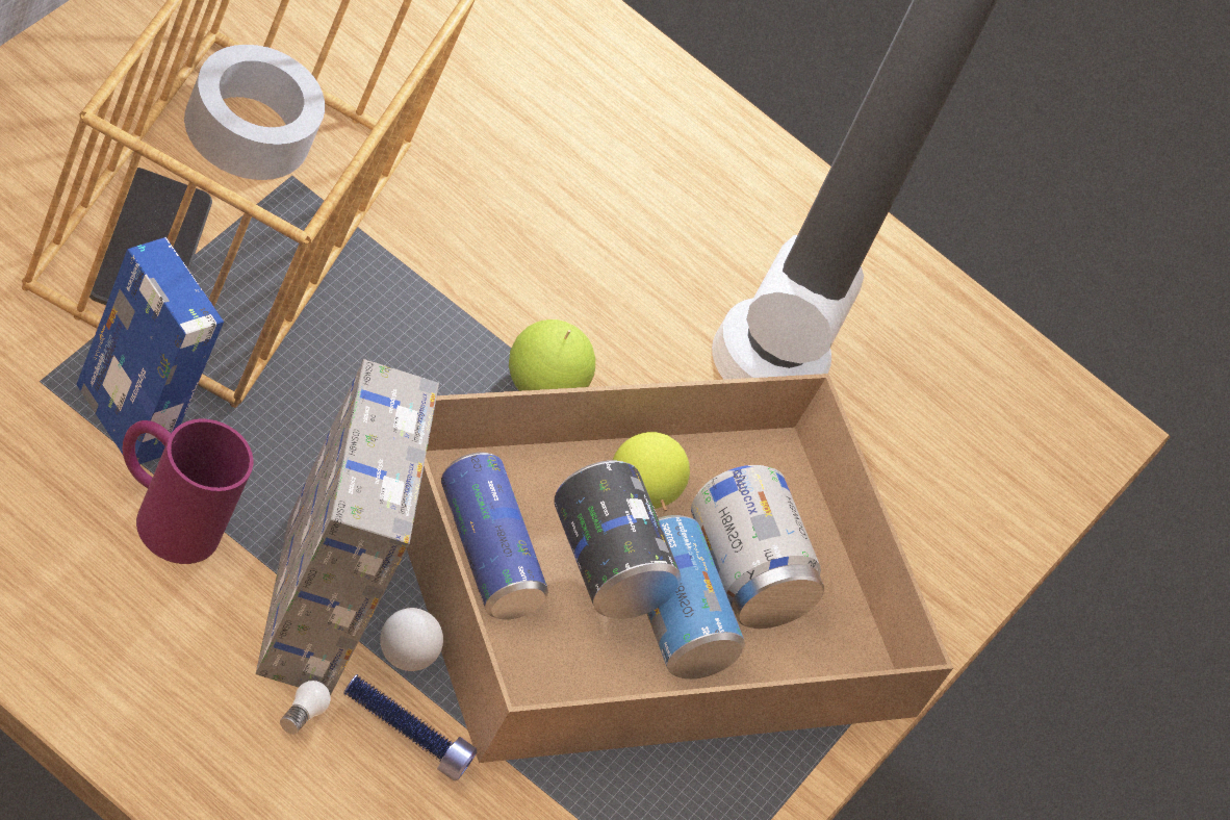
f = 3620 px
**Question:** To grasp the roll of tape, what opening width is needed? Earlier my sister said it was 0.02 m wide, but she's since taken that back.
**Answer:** 0.11 m

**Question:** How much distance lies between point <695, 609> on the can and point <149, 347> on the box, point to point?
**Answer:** 0.49 m

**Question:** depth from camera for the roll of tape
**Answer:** 3.09 m

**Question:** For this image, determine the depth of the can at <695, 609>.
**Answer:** 2.9 m

